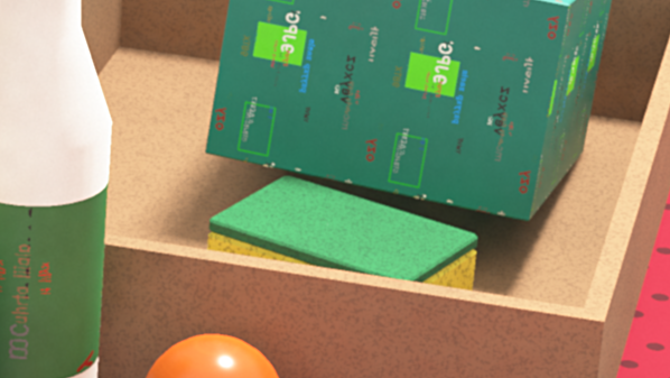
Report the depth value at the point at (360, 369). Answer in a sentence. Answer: It's 1.4 metres away.
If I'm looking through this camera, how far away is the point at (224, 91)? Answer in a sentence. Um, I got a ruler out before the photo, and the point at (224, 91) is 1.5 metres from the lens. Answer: It's 1.5 metres.
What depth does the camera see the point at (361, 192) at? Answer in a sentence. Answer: The depth is 1.6 metres.
